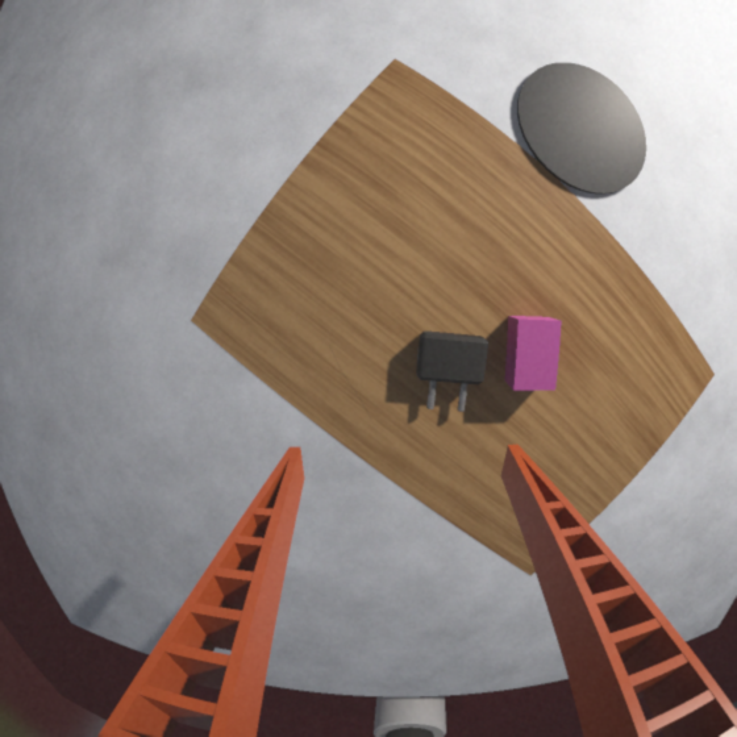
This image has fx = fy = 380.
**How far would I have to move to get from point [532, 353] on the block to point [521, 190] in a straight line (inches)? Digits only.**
3.9

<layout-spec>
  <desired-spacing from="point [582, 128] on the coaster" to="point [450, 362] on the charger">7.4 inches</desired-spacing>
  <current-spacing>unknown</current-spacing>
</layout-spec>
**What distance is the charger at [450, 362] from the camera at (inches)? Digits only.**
8.5

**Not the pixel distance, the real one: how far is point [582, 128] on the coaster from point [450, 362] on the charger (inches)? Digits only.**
7

